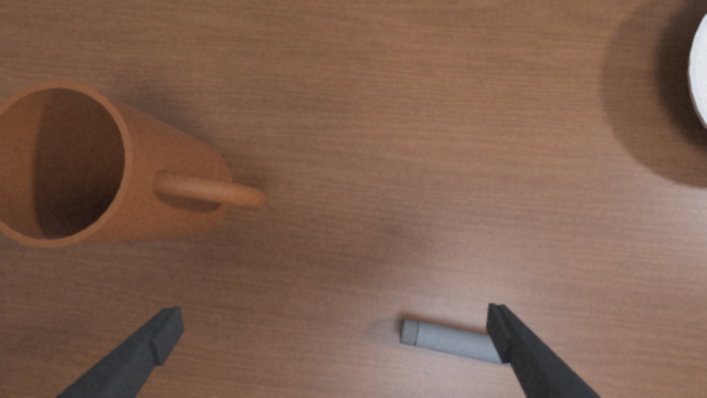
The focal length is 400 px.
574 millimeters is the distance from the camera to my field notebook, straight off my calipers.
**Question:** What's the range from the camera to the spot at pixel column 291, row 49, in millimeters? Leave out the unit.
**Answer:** 256

